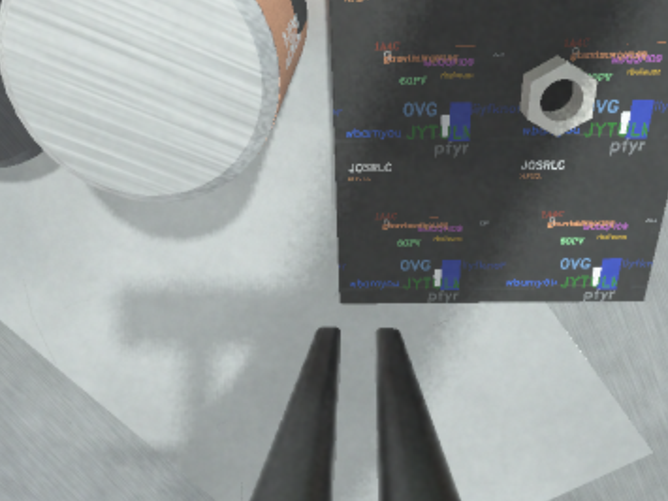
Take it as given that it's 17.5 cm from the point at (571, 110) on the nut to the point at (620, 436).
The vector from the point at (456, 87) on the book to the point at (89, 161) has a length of 12.7 cm.
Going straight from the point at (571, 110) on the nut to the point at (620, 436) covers 17.5 cm.
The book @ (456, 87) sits 22 cm from the camera.
